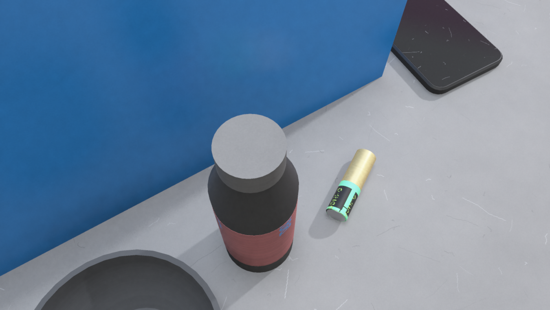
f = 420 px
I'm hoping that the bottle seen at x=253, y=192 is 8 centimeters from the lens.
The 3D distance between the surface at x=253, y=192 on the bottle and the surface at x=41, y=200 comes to 12.7 centimeters.
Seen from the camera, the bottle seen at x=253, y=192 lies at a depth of 17.2 centimeters.
